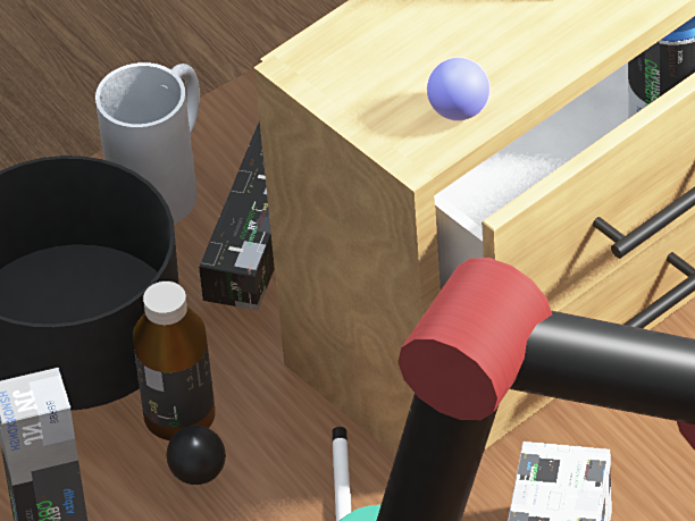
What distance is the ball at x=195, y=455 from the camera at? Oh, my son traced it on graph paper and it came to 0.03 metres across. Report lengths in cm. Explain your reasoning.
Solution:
True size = 3.0 cm (as stated)
Endpoints: (166, 455), (225, 455)
Apparent size = 225 - 166 = 59 px
Focal length ≈ 4840 px
Distance = focal length × true size / apparent size = 4840 × 3.0 / 59 = 246.1 cm
